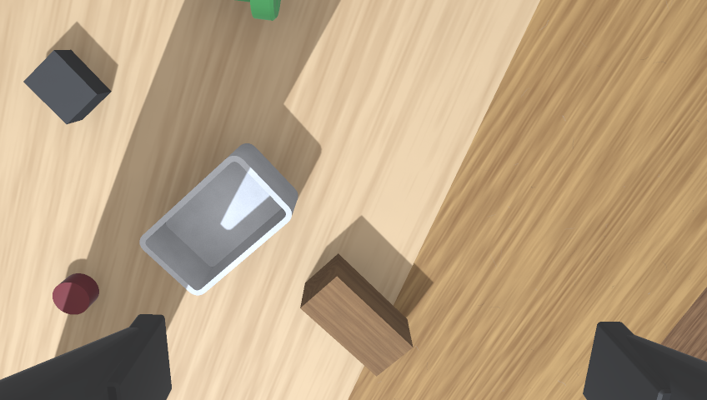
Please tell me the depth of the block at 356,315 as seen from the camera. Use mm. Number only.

352

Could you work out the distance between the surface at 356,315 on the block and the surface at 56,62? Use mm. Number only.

263

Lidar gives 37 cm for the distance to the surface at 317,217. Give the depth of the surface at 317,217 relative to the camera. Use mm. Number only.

370

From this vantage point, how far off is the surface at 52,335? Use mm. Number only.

401

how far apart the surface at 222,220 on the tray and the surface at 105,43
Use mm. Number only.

145

